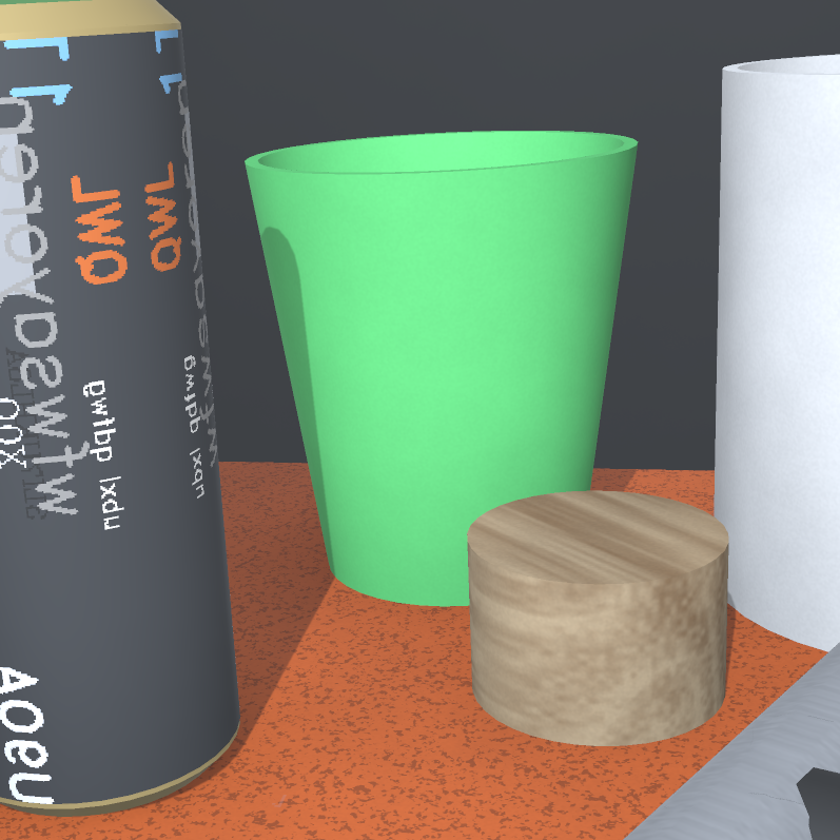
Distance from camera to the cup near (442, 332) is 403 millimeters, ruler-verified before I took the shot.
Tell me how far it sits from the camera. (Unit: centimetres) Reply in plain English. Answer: From what you told me, 40.3 centimeters.
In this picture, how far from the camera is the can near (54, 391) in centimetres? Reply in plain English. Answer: The depth is 30 centimeters.
